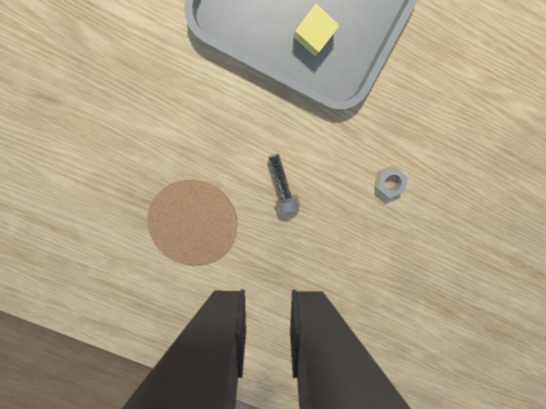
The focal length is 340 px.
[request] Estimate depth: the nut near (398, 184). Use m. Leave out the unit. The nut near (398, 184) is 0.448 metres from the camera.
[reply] 0.448
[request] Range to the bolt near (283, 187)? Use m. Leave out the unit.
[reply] 0.436
